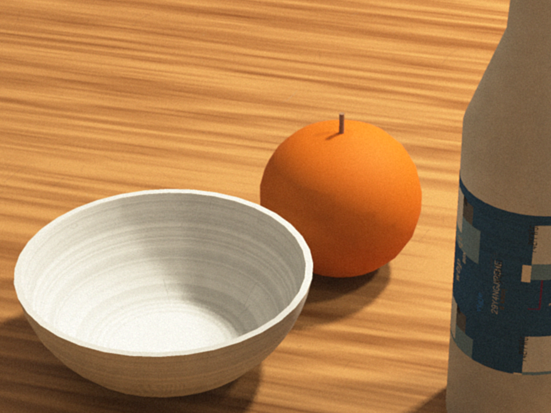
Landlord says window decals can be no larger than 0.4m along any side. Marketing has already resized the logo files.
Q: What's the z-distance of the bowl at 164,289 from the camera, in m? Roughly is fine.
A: 0.77
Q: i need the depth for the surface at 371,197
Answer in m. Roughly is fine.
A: 0.75
